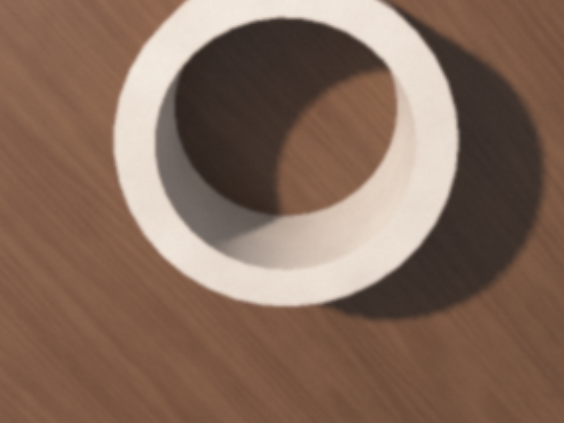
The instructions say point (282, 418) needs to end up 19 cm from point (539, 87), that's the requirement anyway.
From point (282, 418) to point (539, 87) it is 15.2 cm.
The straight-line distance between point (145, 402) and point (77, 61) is 13 cm.
